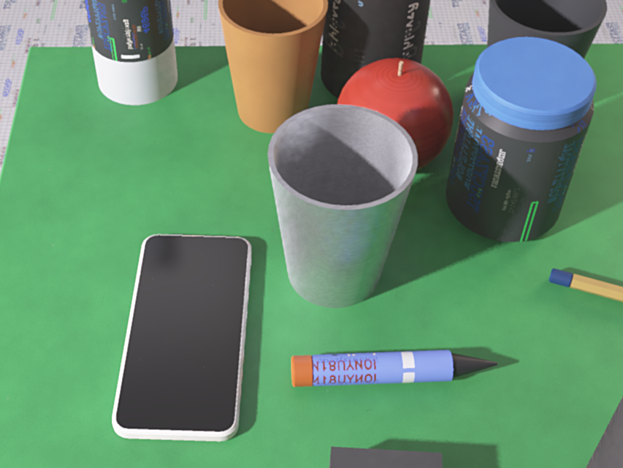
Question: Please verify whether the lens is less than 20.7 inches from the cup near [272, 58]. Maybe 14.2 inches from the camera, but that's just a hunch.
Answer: Nope

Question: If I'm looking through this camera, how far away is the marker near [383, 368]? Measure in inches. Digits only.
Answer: 21.8

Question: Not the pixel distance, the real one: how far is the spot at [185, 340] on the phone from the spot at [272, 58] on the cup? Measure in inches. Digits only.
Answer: 7.8

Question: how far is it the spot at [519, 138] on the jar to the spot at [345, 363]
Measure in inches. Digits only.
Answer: 6.5

